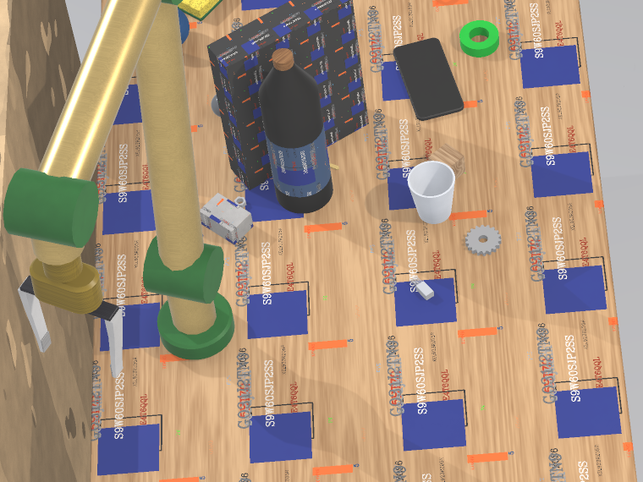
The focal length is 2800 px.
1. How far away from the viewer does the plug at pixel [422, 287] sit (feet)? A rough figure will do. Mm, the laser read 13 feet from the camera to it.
13
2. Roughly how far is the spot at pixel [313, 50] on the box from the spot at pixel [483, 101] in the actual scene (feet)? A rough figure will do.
1
